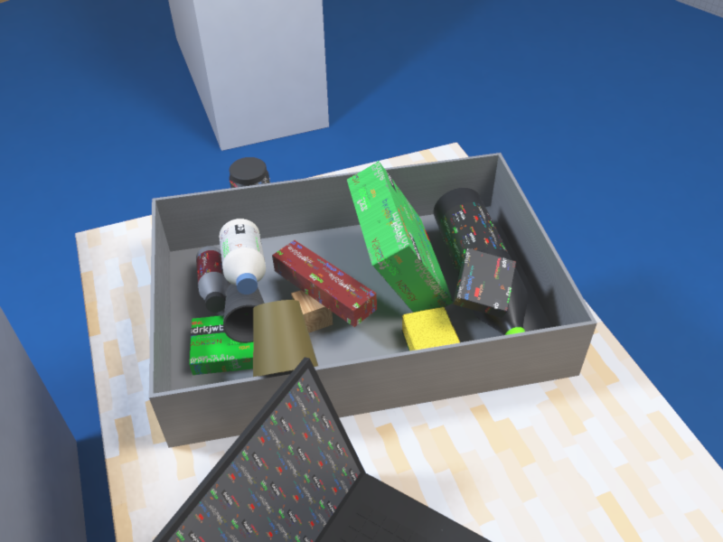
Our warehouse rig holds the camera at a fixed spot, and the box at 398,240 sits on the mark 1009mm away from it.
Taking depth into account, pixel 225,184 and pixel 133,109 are 620mm apart.
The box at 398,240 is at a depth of 1009mm.
